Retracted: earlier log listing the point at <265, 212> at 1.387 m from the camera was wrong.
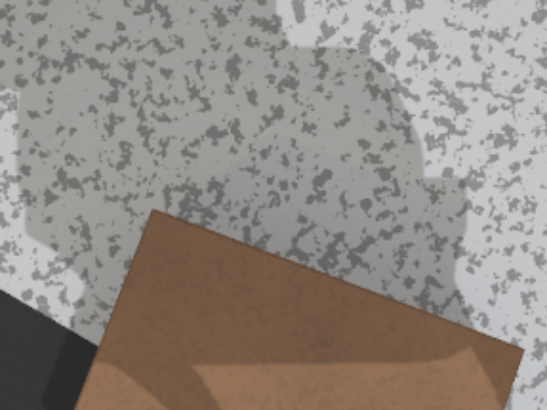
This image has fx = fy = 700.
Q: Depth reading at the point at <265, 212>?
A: 0.236 m
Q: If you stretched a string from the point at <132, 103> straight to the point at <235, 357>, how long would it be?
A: 0.096 m
